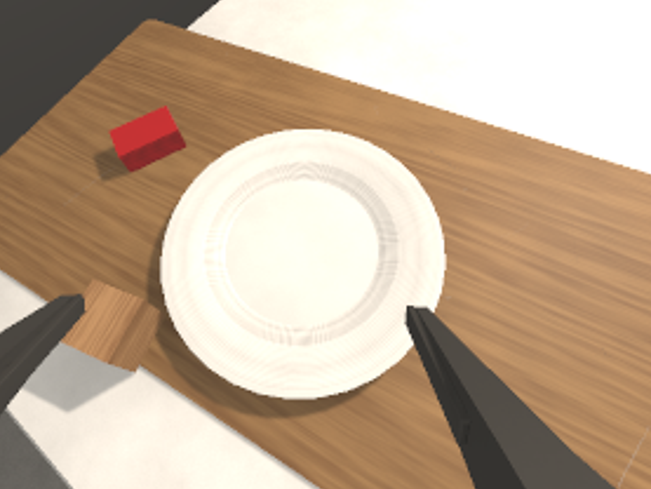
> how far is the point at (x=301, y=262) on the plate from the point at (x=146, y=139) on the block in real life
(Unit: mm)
A straight line from the point at (x=146, y=139) on the block to the point at (x=301, y=262) on the plate would be 141 mm long.
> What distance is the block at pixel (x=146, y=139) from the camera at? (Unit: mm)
The distance from the camera to the block at pixel (x=146, y=139) is 275 mm.
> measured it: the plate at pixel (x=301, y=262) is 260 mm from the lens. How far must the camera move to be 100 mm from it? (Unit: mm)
It works out to 160 mm.
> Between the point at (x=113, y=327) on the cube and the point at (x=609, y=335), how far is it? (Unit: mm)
Measured in 3D, the distance from the point at (x=113, y=327) on the cube to the point at (x=609, y=335) is 262 mm.
